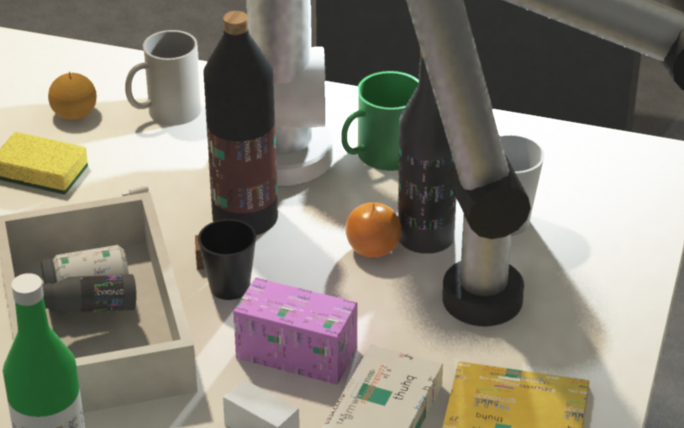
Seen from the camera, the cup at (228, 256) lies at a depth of 2.13 m.
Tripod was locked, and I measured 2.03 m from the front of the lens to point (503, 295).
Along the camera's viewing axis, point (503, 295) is 2.03 m out.
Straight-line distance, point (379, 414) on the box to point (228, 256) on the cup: 0.28 m.
